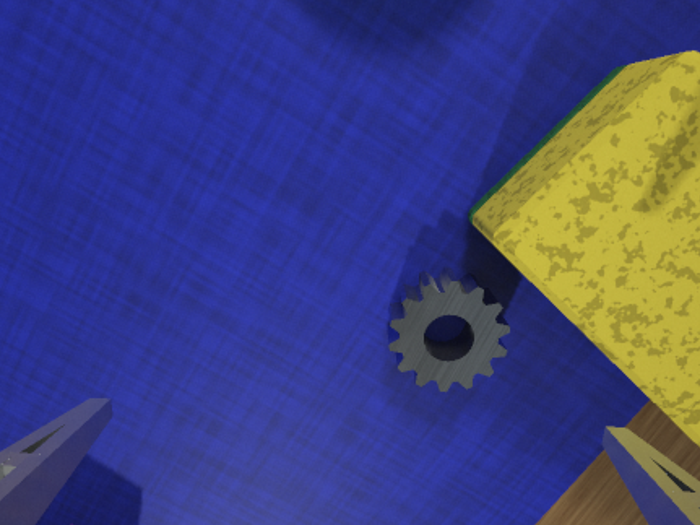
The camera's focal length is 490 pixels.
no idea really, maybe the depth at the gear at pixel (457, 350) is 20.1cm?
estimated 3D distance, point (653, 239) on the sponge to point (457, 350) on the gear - 6.3cm
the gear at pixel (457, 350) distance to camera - 15.4cm
